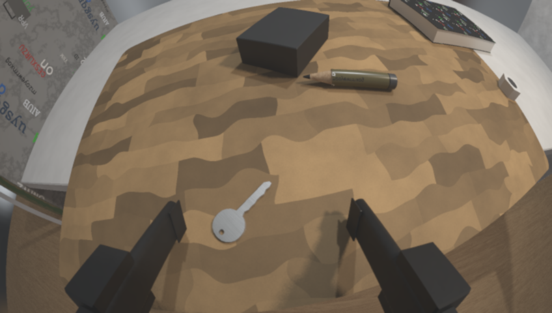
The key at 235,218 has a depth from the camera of 0.133 meters.
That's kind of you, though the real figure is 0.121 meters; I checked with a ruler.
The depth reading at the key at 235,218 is 0.121 meters.
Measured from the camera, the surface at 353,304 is 0.72 meters away.
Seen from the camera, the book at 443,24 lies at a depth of 0.189 meters.
